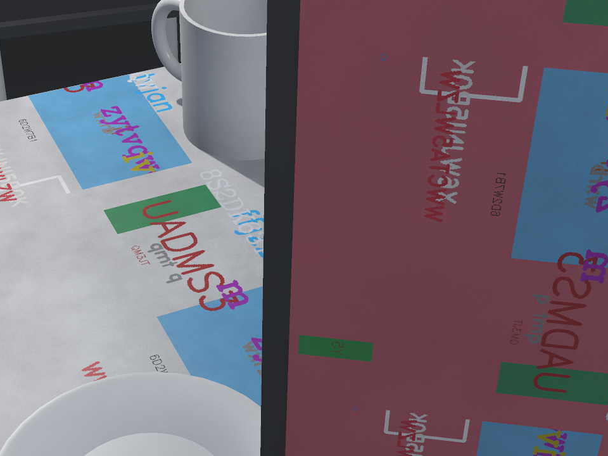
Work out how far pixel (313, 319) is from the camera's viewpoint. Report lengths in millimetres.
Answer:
393 millimeters
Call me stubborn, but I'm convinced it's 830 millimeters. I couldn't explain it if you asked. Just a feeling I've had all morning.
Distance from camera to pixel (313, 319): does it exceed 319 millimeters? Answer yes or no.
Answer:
yes
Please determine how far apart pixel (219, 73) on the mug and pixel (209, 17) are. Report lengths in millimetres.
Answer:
72 millimeters
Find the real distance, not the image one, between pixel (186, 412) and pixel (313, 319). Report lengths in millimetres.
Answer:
246 millimeters
